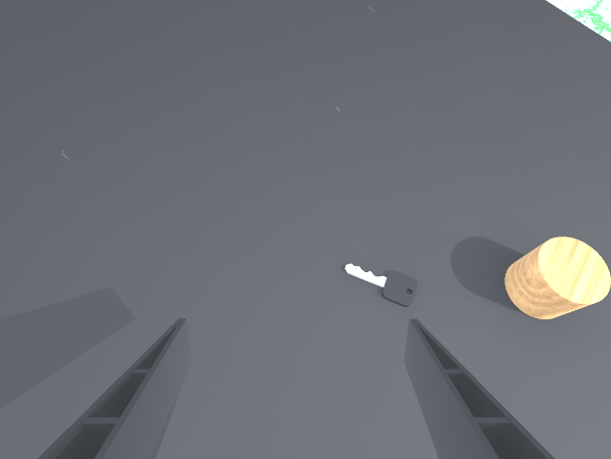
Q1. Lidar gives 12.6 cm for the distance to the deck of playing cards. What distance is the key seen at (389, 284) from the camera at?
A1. Approx. 25.3 cm

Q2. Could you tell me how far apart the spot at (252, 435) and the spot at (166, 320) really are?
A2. Approx. 8.7 cm

